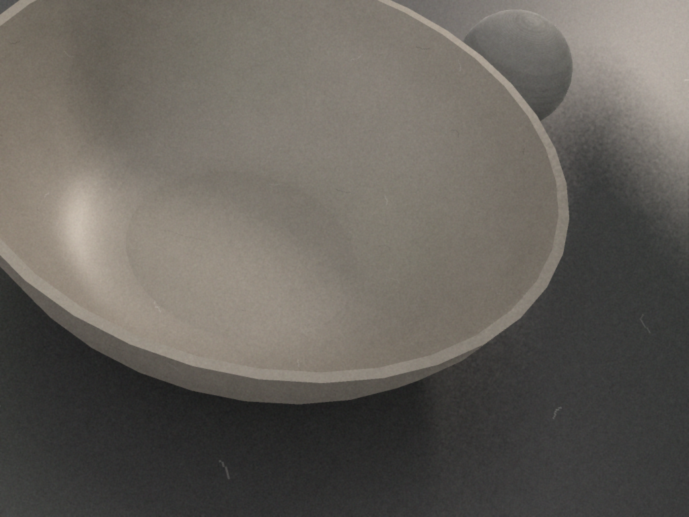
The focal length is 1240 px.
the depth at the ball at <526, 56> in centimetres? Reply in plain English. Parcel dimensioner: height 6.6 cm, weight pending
It's 40.4 cm away.
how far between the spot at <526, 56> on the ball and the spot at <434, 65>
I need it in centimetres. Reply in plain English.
3.9 cm or so.
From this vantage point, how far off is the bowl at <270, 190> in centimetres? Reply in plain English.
Its depth is about 37.8 cm.
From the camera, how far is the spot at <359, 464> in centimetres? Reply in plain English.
31.9 cm from the camera.
